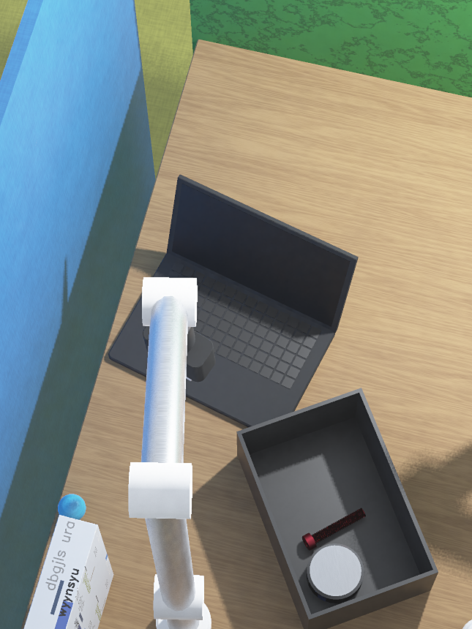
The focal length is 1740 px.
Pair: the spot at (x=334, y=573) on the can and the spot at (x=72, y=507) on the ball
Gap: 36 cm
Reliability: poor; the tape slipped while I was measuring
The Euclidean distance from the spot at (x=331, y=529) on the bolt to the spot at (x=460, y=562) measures 20 cm.
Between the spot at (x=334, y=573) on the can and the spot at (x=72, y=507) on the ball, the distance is 41 cm.
